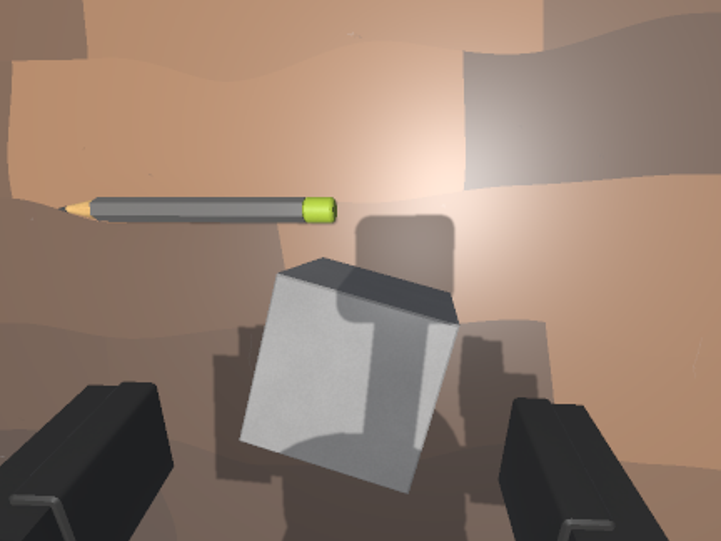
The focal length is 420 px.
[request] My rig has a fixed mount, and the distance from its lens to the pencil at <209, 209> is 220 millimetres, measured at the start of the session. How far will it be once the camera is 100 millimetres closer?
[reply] 120 millimetres
